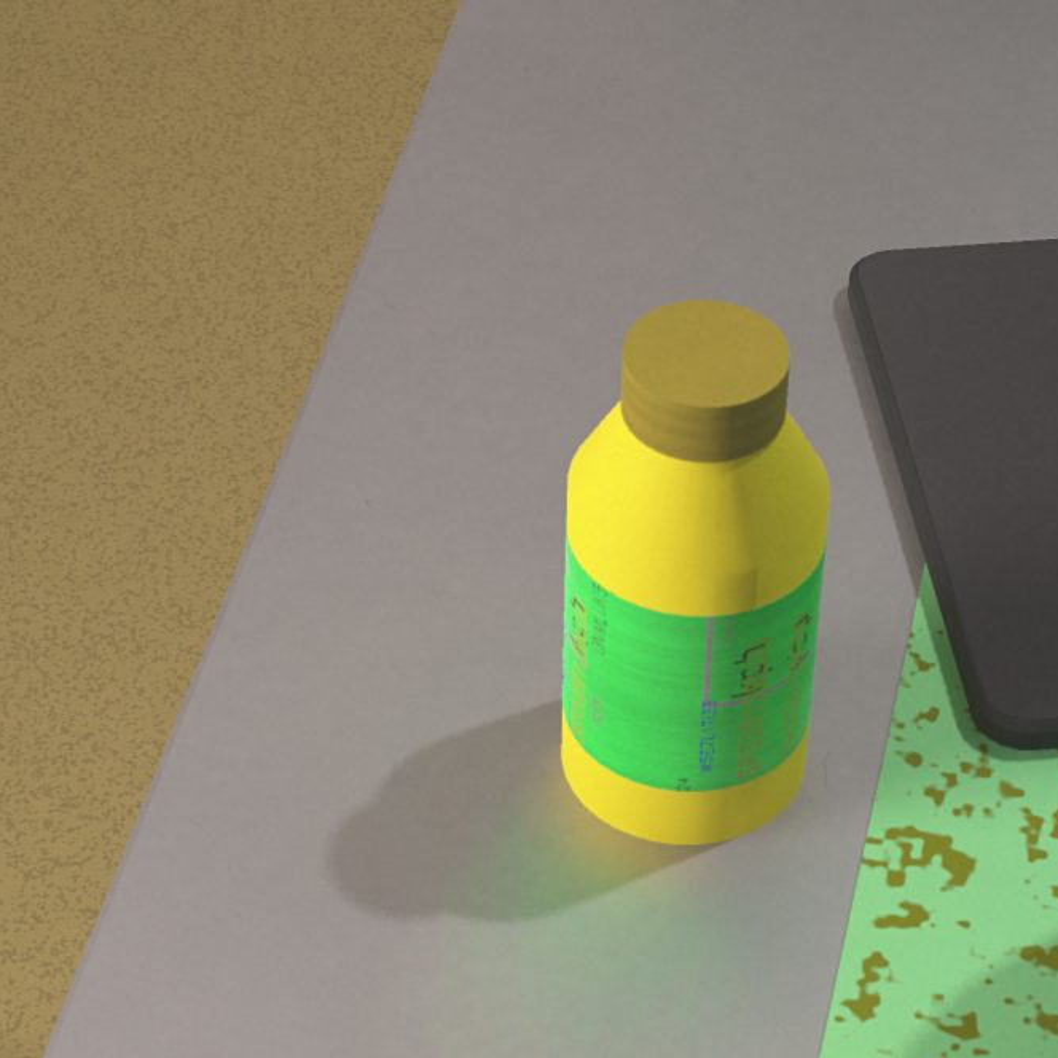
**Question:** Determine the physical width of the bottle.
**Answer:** Approximately 1.9 in

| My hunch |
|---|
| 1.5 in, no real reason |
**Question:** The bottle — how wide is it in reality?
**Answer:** Approximately 1.9 in

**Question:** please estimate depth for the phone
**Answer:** Approximately 29.7 in

